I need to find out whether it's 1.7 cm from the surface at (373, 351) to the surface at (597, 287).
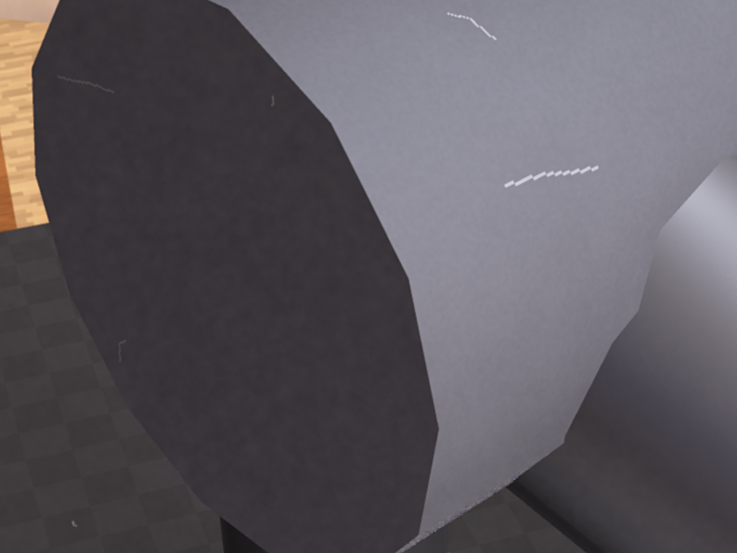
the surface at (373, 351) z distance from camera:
20.6 cm
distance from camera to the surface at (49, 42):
23.8 cm
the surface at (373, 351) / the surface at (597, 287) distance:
3 cm
